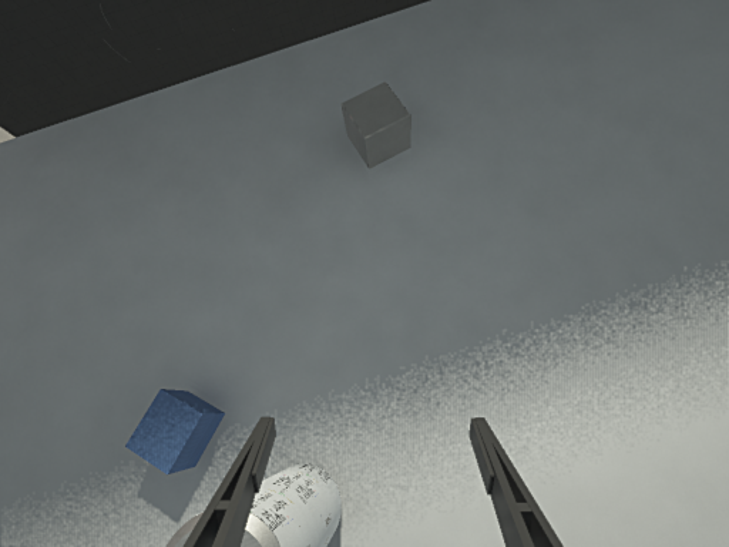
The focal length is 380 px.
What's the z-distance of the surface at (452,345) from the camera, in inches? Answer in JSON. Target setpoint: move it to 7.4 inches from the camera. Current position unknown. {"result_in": 11.4}
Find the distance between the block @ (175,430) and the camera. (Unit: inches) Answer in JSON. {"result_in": 10.1}
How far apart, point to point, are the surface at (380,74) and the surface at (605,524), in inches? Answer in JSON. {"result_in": 16.2}
